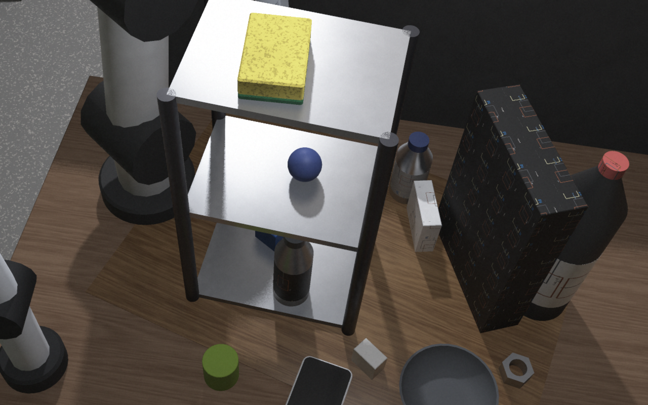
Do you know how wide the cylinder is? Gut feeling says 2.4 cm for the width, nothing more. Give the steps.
Depth ≈ 99.3 cm
Edges: (202, 367), (238, 367)
Apparent size = 238 - 202 = 36 px
Focal length ≈ 780 px
Real size = depth · apparent size / focal length = 99.3 · 36 / 780 = 4.6 cm
